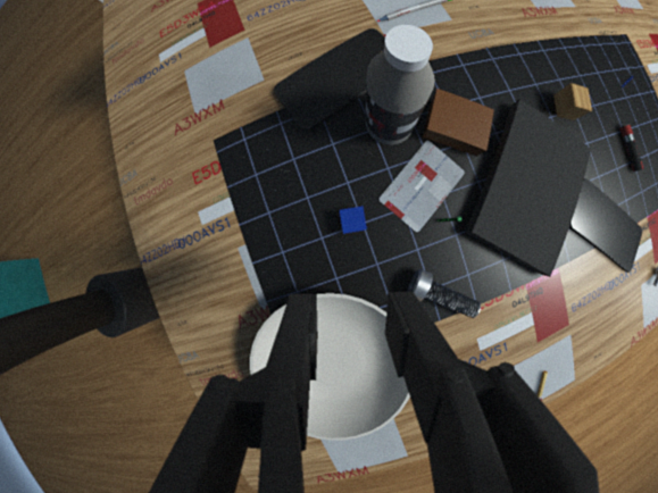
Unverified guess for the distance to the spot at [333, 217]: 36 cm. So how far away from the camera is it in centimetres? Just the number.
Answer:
32.5
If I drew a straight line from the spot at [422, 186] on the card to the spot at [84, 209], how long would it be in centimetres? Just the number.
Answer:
172
